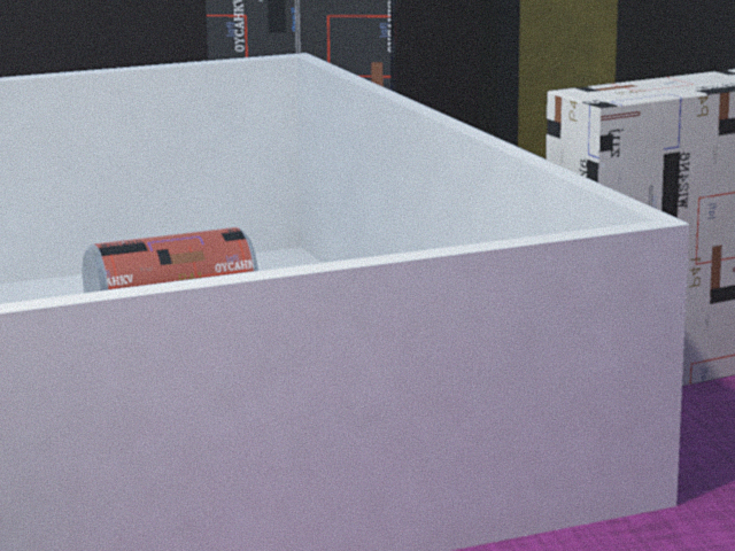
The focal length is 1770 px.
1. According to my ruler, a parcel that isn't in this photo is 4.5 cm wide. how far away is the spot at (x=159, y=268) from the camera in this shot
130.8 cm
